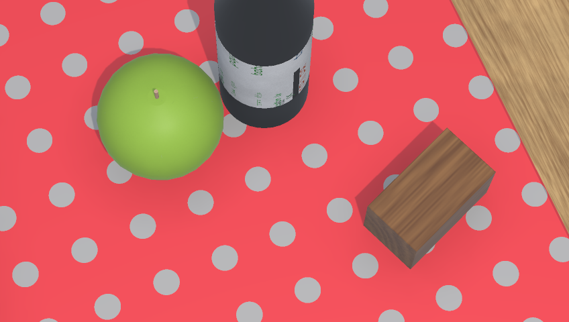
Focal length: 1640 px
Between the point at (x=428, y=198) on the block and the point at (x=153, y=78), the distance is 18.9 cm.
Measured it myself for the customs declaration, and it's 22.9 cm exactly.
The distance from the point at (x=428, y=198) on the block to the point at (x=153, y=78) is 22.9 cm.
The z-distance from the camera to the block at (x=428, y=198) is 126.2 cm.
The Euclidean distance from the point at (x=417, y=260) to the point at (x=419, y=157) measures 8.5 cm.
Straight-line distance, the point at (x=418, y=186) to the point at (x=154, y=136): 20.6 cm.
